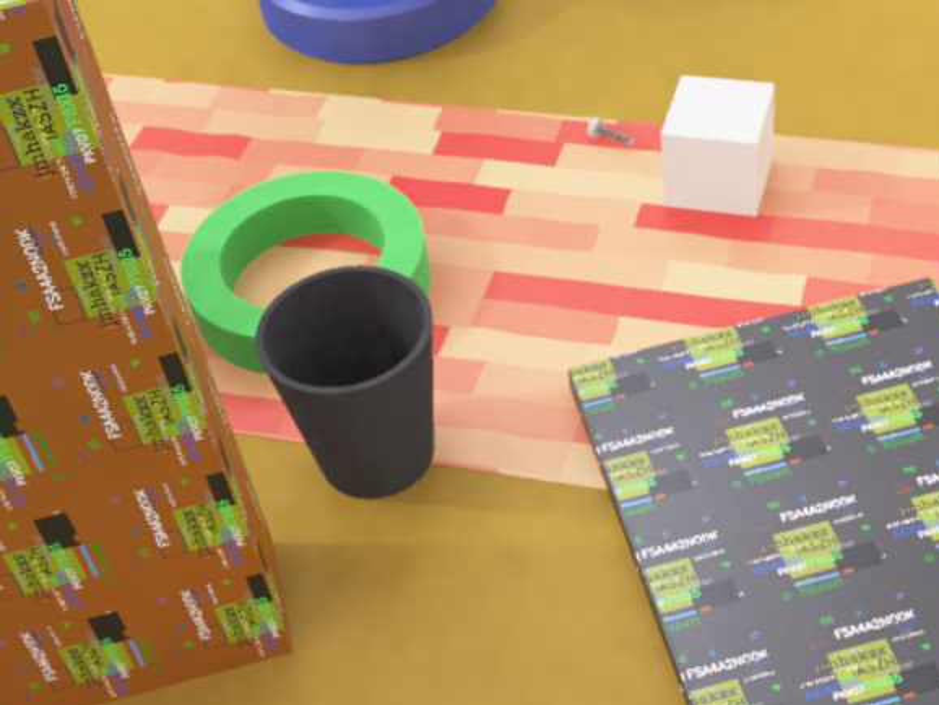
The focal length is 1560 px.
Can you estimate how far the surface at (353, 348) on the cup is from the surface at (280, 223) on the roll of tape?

Roughly 12.5 cm.

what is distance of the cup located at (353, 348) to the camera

Roughly 64 cm.

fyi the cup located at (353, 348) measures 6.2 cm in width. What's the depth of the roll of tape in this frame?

Roughly 73.6 cm.

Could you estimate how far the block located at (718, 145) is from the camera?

Roughly 69.7 cm.

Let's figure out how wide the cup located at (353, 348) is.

6.2 cm.

